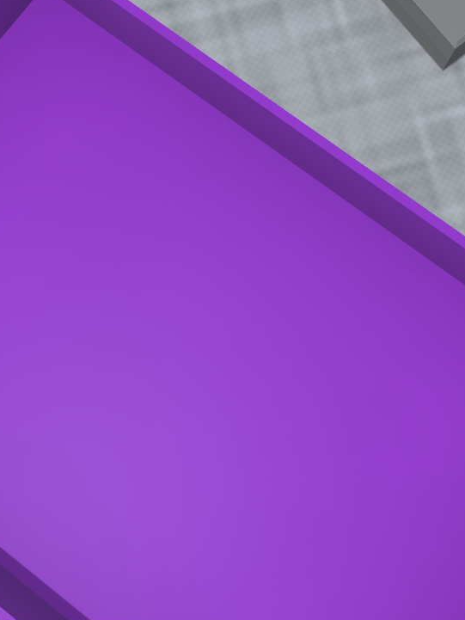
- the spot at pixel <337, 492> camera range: 213 millimetres
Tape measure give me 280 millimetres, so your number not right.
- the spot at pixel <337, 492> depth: 280 millimetres
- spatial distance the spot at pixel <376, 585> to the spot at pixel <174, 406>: 109 millimetres
